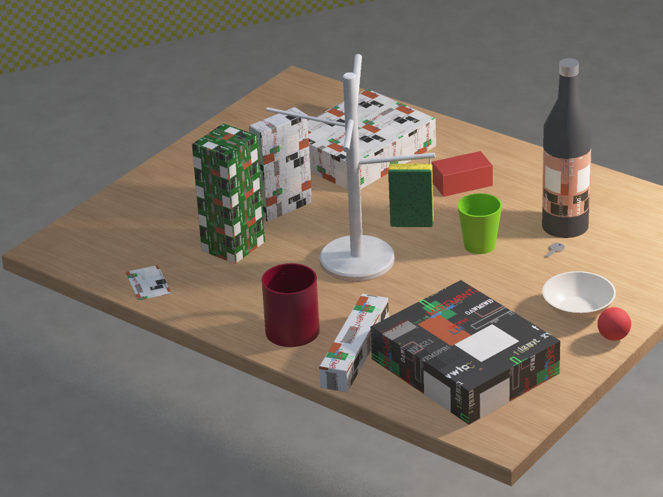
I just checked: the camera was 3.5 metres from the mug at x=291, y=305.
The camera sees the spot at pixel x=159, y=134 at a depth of 6 metres.
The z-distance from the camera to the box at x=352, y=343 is 3.5 metres.
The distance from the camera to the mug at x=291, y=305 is 3.5 metres.
